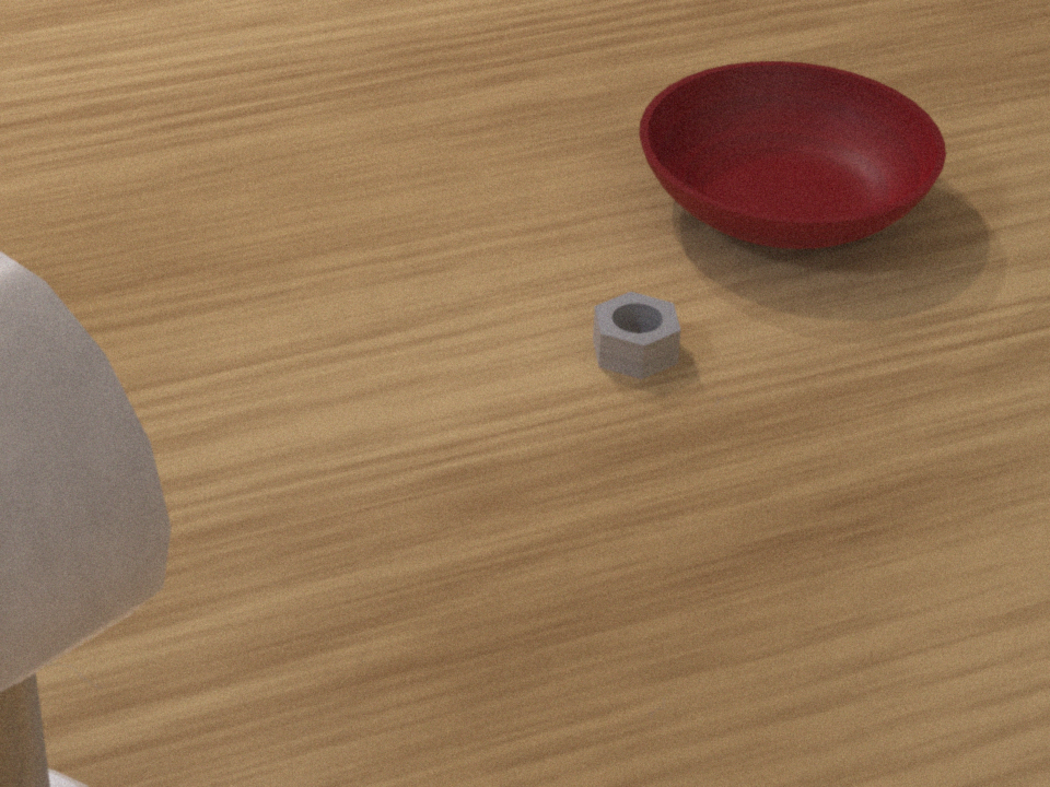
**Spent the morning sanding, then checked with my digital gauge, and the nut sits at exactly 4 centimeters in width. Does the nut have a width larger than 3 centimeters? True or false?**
True

